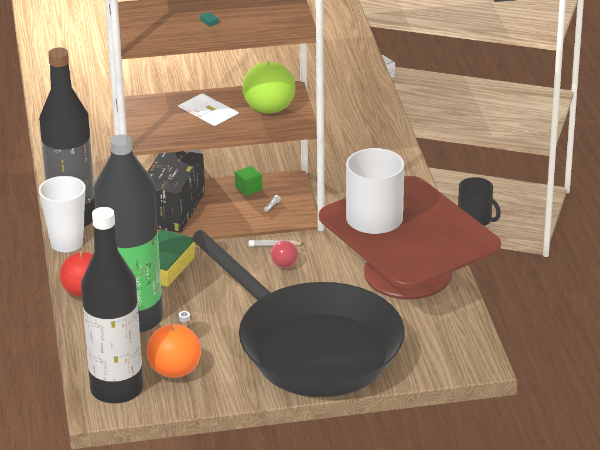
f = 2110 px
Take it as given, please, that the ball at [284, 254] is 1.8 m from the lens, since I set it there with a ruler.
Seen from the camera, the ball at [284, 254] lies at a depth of 1.8 m.
